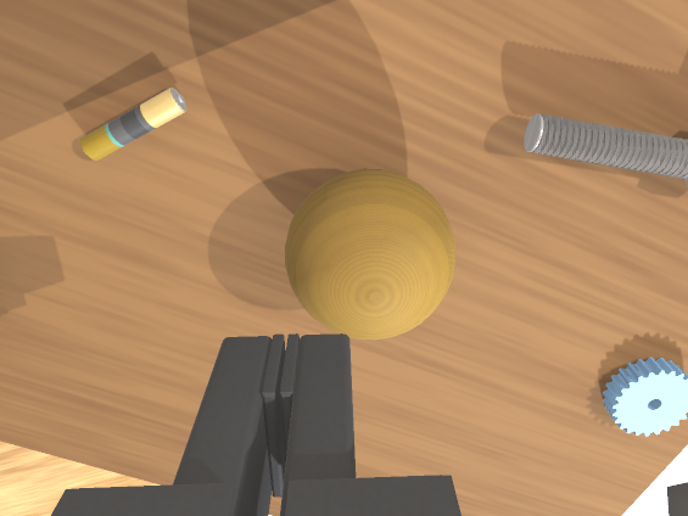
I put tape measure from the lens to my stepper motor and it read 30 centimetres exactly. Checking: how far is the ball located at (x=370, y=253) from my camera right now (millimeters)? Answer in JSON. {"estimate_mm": 174}
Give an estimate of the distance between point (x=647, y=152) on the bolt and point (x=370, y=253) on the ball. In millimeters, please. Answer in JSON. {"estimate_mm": 122}
